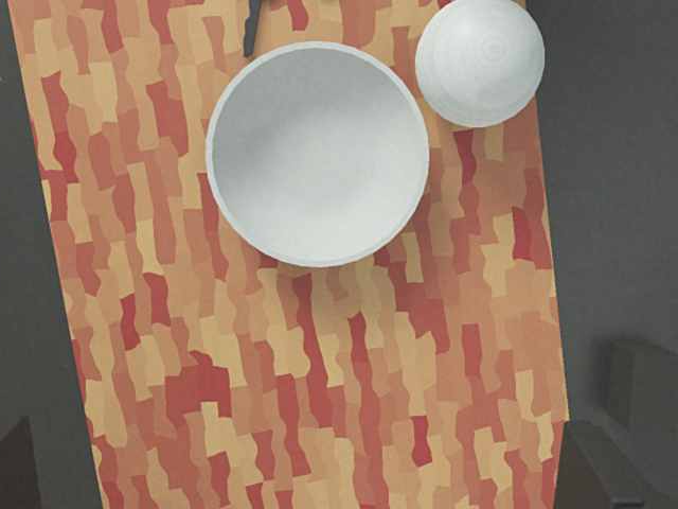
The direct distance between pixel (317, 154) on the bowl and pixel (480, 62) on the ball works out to 9.7 centimetres.
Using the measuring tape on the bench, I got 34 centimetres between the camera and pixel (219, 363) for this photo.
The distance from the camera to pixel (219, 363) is 34 centimetres.
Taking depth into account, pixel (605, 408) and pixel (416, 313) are 11.9 centimetres apart.
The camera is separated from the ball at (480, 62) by 26.5 centimetres.
